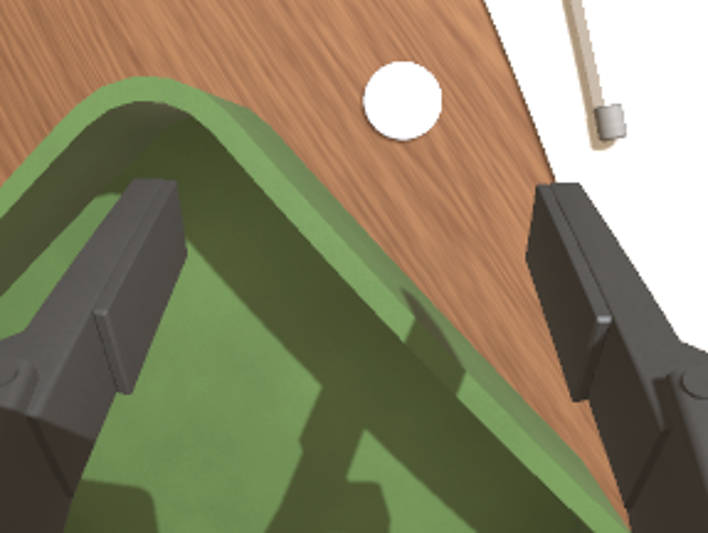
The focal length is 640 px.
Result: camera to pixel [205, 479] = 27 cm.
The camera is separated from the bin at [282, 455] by 26.6 cm.
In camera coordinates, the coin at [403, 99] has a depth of 24.1 cm.
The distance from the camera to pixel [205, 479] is 27 cm.
